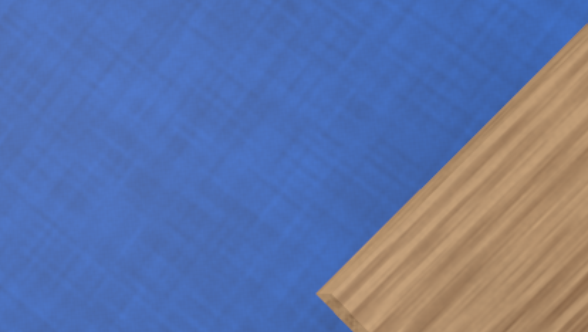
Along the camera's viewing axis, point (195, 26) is 13 cm out.
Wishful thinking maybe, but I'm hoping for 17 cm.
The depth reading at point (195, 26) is 13 cm.
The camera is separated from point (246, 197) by 13 cm.
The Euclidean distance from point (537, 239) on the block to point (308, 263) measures 3 cm.
